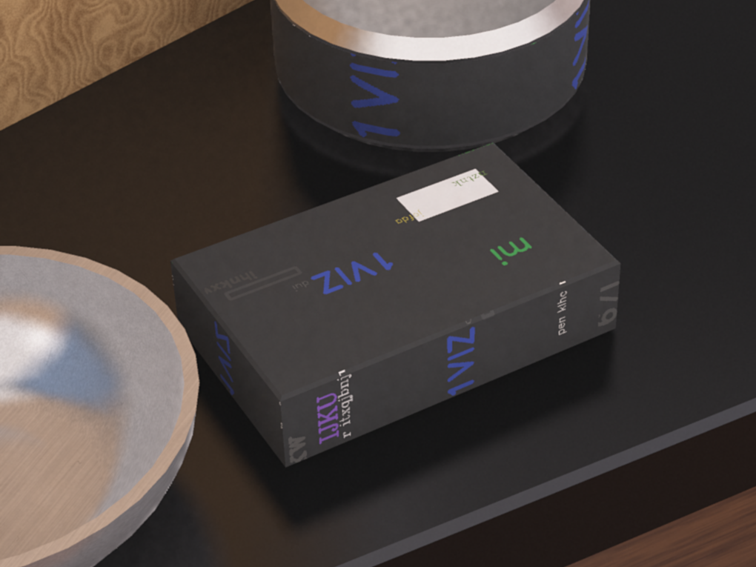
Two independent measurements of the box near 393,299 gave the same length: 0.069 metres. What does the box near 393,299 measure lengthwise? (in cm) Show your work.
True size = 6.9 cm (from the question)
No estimate is needed, so the answer is 6.9 cm.
